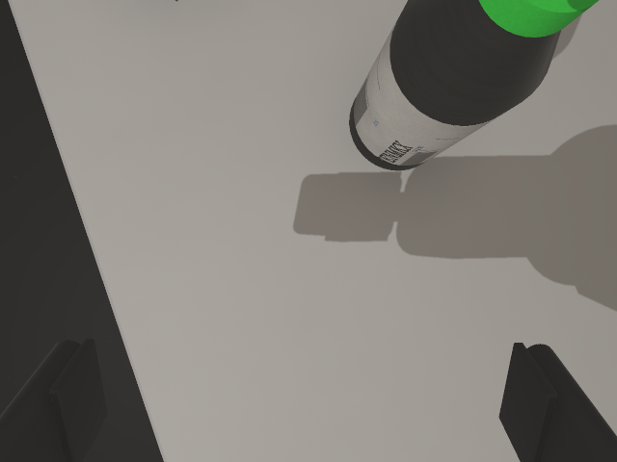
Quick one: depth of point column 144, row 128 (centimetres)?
25.4 cm
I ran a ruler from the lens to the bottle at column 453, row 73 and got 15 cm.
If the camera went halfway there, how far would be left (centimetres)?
7.5 cm
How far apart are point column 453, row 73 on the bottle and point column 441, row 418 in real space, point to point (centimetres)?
18.2 cm
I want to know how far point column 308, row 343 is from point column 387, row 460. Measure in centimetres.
7.2 cm
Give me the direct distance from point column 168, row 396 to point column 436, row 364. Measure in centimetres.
13.7 cm
